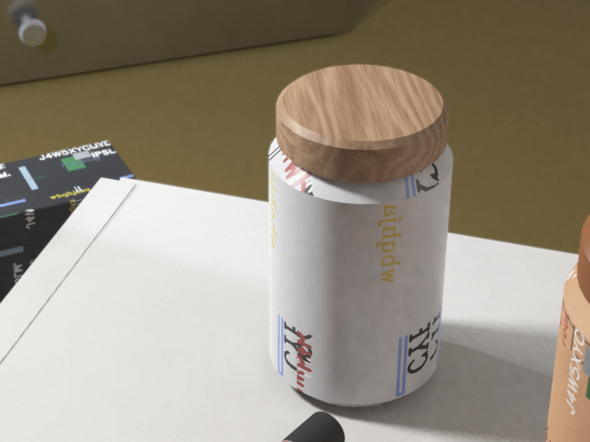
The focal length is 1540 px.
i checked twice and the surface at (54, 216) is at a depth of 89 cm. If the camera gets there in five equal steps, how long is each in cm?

17.8

